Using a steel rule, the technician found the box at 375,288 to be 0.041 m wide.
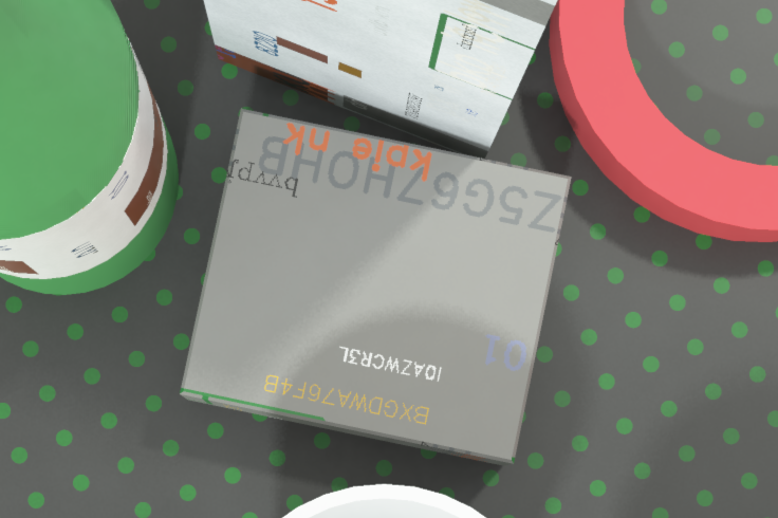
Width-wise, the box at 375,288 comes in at 0.041 m.
